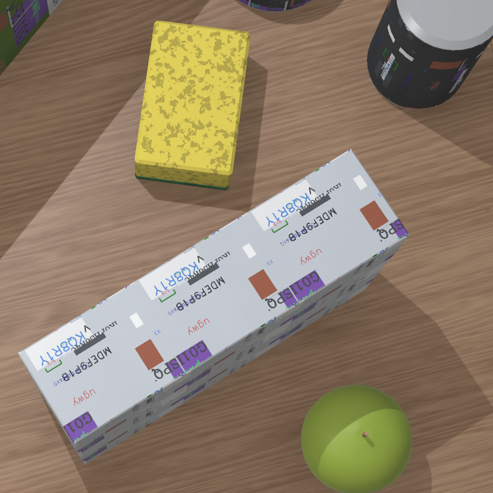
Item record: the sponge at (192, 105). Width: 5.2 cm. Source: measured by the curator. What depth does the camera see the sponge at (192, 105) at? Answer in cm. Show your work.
Physical size ≈ 5.2 cm (your figure)
Opposite edges: (143, 98), (240, 111)
Size in the image = √((240 - 143)² + (111 - 98)²) = 98 px
Focal length ≈ 1470 px
Depth = focal length · physical size / size in the image = 1470 · 5.2 / 98 = 78.0 cm
